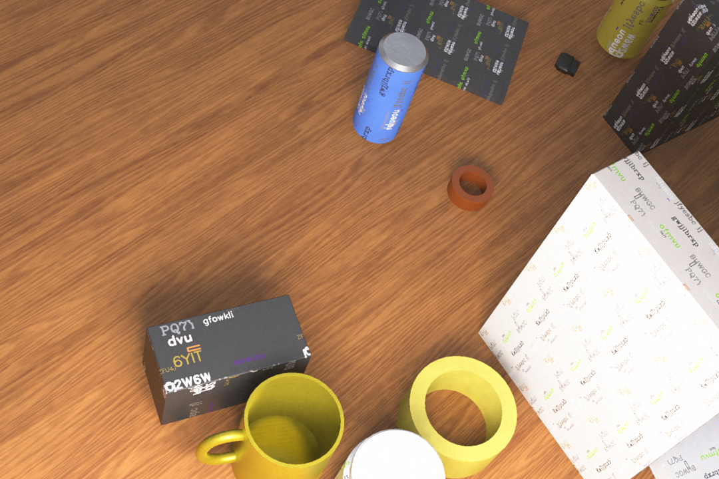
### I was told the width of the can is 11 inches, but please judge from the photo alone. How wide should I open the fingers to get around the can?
About 2 inches.

